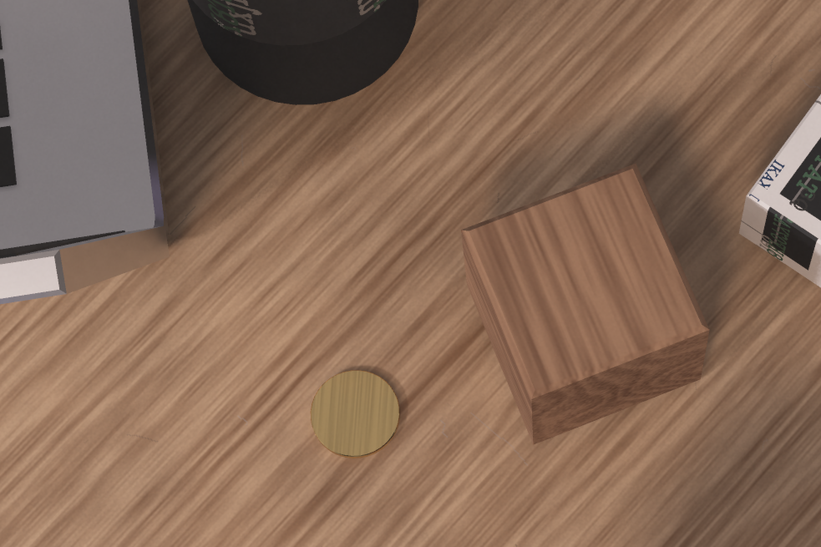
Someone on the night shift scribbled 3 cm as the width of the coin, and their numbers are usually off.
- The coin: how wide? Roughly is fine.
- 2 cm
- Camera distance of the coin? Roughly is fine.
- 67 cm
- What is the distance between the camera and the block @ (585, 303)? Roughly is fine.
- 63 cm
